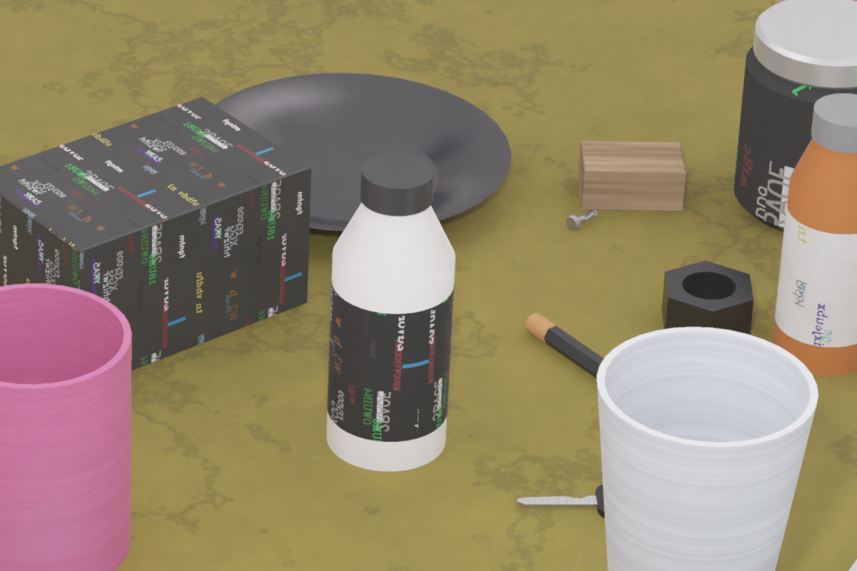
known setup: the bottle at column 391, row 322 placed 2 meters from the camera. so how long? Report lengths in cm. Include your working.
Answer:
Depth ≈ 200.0 cm (as stated)
Endpoints: (384, 471), (398, 153)
Span in pixels = √((398 - 384)² + (471 - 153)²) = 318 px
Focal length ≈ 3900 px
Real span = depth · span in pixels / focal length = 200.0 · 318 / 3900 = 16.3 cm
